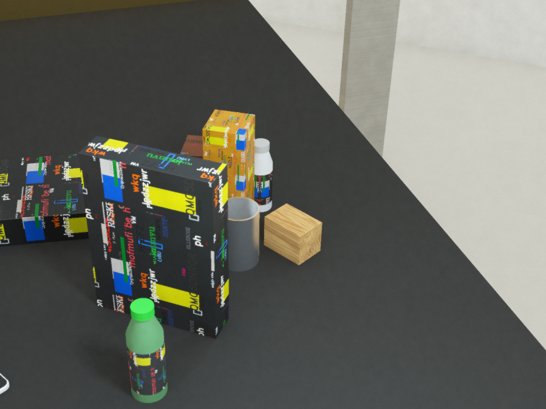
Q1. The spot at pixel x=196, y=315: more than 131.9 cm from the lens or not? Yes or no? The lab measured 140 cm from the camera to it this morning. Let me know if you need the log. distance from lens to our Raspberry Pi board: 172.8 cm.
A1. Yes.

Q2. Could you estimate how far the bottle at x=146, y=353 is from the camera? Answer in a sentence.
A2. That's 123.6 cm.

